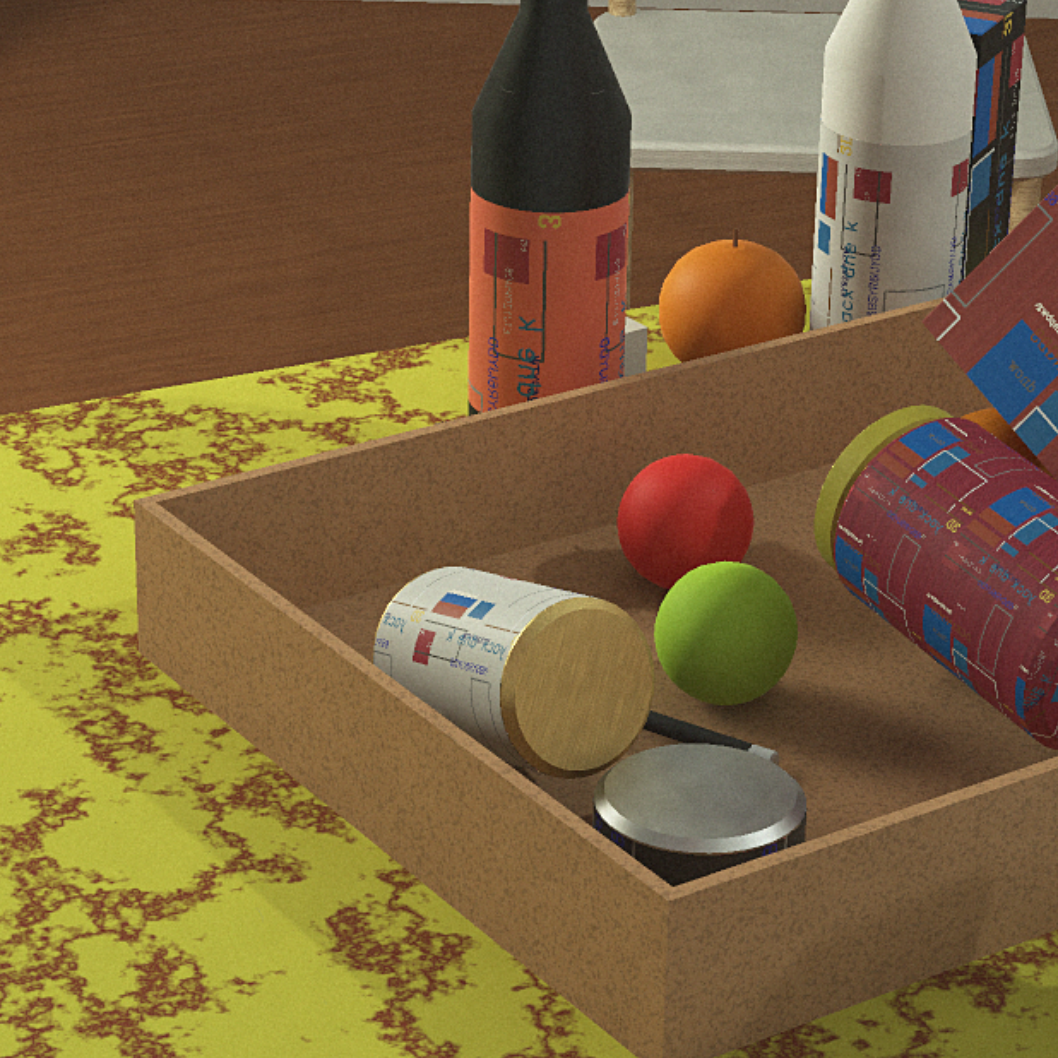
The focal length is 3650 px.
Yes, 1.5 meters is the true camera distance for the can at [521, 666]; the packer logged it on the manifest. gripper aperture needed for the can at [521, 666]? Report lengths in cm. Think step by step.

Distance ≈ 150.0 cm (your figure)
Opposite edges: (489, 749), (539, 586)
Apparent span = √((539 − 489)² + (749 − 586)²) = 170 px
True span = distance × apparent span / focal length = 150.0 × 170 / 3650 = 7.0 cm
